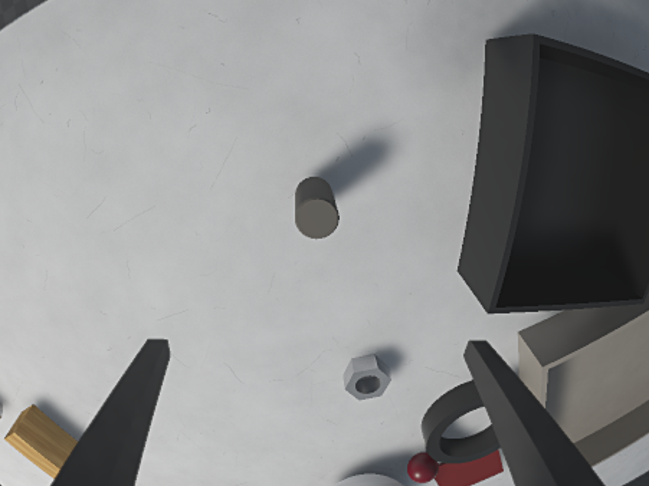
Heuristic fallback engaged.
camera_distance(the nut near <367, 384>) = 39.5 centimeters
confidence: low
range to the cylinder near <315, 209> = 19.7 centimeters
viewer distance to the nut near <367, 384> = 30 centimeters
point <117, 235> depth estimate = 24.2 centimeters
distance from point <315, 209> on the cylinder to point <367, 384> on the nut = 17.2 centimeters
